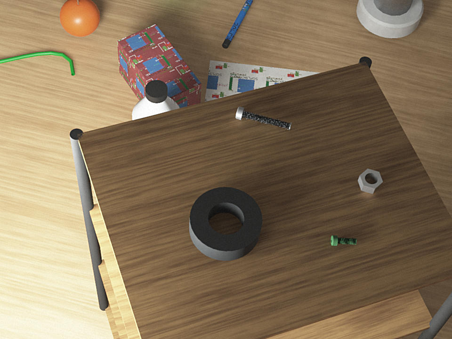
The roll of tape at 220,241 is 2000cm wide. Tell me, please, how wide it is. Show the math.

2000cm can't be right, so I'll go by the picture.
Distance from the camera ~ 73.8 cm
Edges: (189, 223), (262, 223)
Size in the image = 262 - 189 = 73 px
Focal length ~ 840 px
Actual size = distance from the camera * size in the image / focal length = 73.8 * 73 / 840 = 6.4 cm
